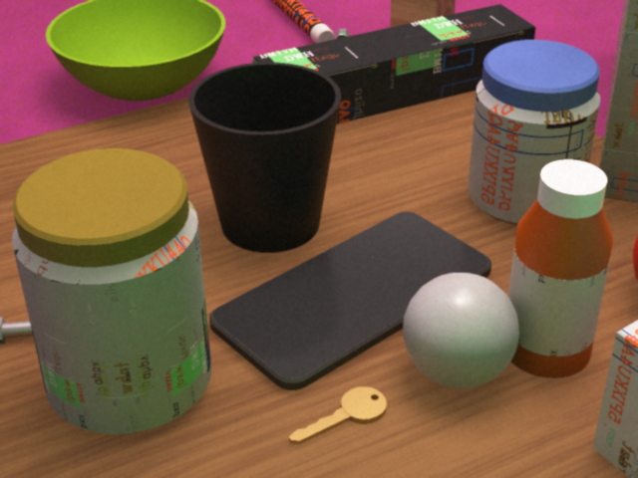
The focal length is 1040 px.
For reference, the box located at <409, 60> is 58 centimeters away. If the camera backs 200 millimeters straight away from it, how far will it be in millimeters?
780

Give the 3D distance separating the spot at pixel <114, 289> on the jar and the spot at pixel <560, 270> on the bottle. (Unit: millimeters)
162

